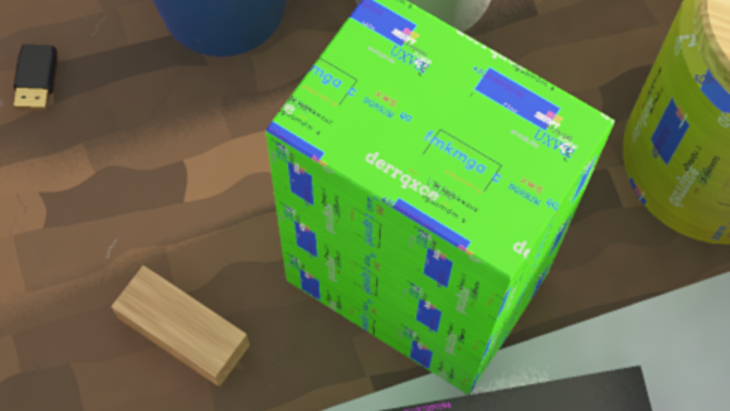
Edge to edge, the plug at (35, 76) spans 18 millimetres.
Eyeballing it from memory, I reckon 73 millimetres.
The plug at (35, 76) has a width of 18 millimetres.
